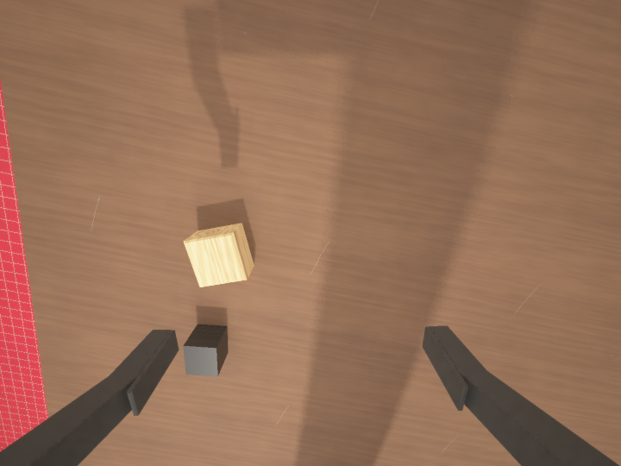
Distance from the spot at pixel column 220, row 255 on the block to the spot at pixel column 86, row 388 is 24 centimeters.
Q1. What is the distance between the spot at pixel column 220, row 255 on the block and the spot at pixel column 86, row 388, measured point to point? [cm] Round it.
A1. 24 centimeters

